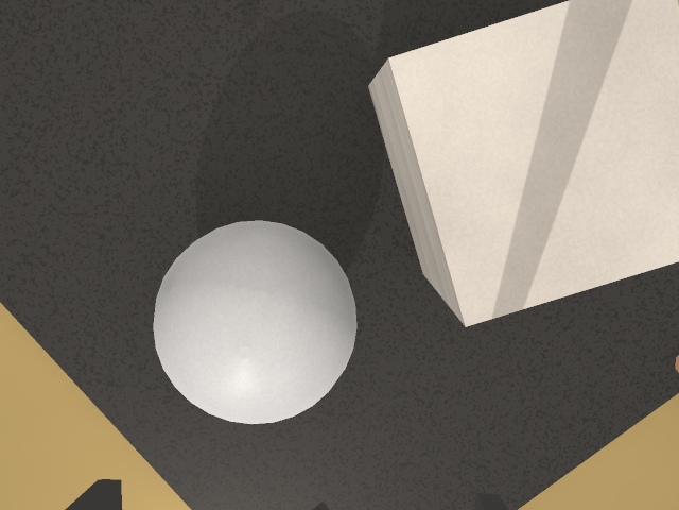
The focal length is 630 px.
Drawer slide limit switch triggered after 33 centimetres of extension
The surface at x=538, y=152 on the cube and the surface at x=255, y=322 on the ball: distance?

7.6 centimetres

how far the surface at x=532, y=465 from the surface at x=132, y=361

14.2 centimetres

